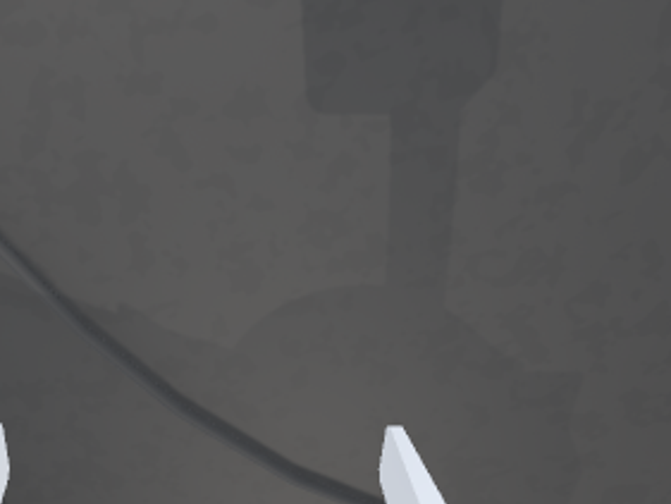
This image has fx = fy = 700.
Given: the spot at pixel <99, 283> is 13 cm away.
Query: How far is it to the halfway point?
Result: 6.5 cm
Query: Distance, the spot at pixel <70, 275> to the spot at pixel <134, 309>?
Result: 1.4 cm
